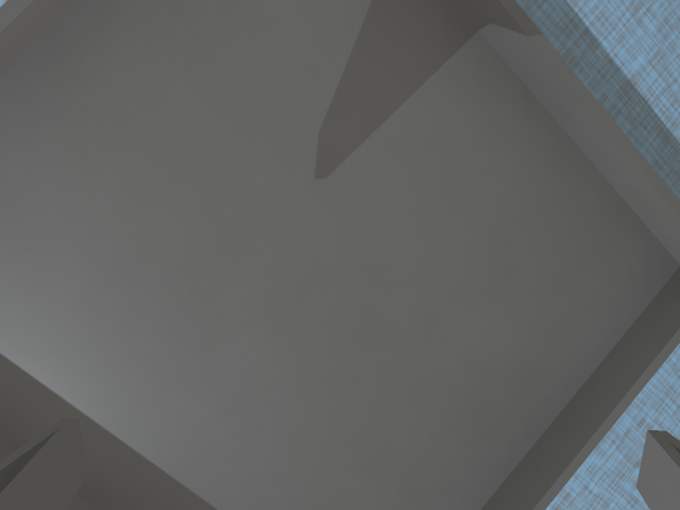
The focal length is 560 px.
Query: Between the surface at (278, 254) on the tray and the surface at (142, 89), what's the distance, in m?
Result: approximately 0.067 m
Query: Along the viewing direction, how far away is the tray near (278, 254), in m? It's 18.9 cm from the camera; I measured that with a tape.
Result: 0.189 m
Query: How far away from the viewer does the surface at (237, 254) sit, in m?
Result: approximately 0.186 m
